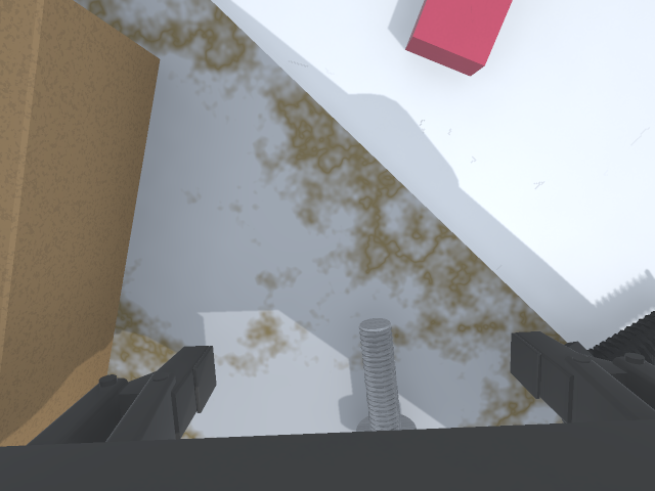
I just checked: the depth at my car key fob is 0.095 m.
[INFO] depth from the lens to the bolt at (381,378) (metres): 0.143
